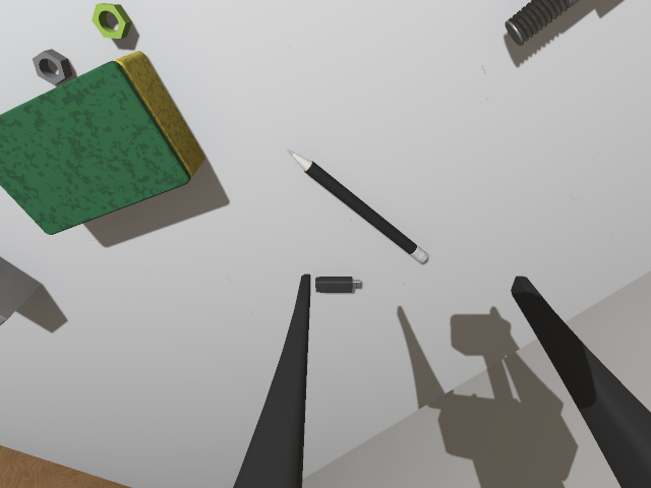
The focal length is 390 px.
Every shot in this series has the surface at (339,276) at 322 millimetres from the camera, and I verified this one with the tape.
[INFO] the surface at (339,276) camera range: 322 millimetres
